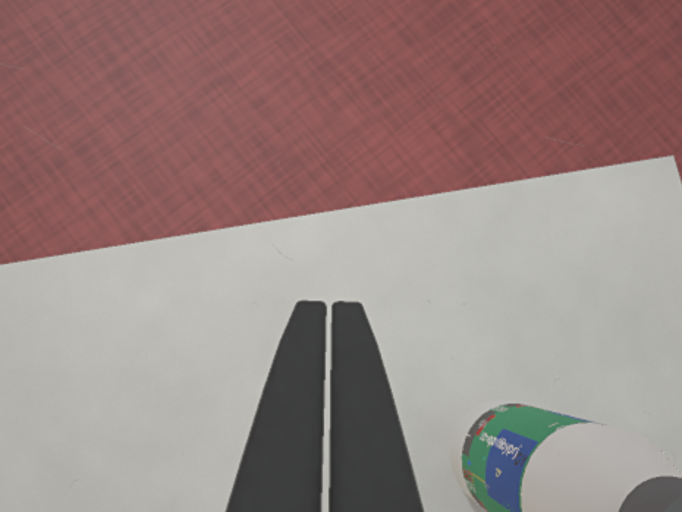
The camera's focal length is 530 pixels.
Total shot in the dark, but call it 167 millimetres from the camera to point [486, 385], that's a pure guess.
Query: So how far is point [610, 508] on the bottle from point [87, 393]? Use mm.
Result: 194 millimetres
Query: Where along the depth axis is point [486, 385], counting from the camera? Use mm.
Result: 241 millimetres
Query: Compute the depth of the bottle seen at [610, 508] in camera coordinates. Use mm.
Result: 139 millimetres
